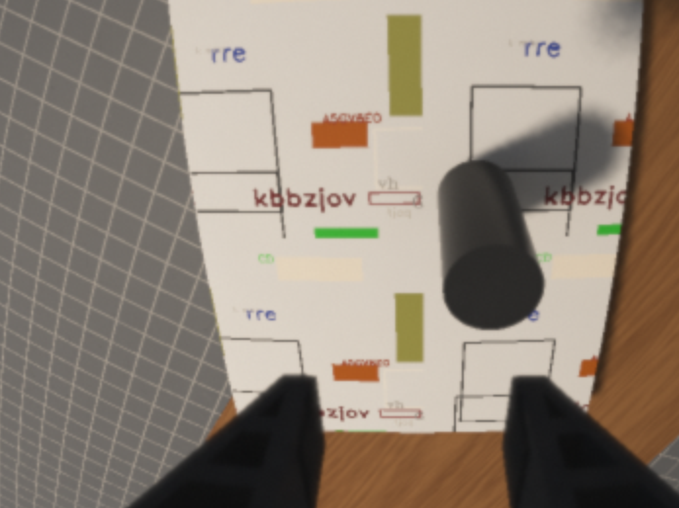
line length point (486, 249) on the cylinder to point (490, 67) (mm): 73
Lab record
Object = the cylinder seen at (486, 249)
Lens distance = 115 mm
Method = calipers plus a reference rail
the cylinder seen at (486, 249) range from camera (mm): 115
